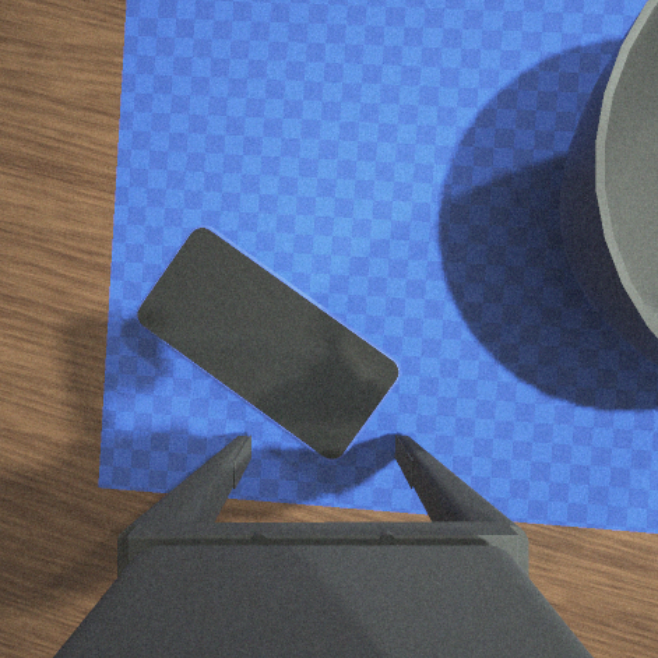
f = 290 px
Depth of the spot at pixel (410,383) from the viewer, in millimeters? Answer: It's roughly 164 millimeters from the lens.
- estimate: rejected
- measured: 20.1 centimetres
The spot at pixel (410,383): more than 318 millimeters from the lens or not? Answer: No.
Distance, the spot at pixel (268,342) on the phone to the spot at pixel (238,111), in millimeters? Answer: 165 millimeters
